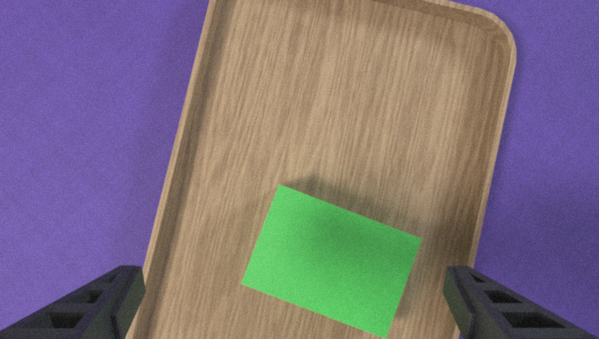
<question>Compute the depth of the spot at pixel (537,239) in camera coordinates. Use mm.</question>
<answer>267</answer>
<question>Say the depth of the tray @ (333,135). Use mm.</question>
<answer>264</answer>
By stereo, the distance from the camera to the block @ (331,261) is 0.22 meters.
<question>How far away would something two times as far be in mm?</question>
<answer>440</answer>
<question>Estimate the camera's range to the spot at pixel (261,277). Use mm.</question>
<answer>219</answer>
